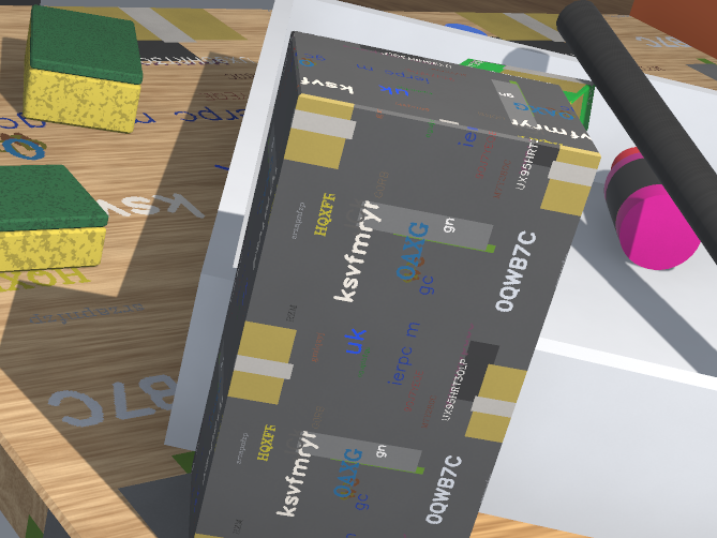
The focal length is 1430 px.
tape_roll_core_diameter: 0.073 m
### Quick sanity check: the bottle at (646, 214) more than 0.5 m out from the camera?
Yes.

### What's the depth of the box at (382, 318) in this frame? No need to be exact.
About 0.44 m.

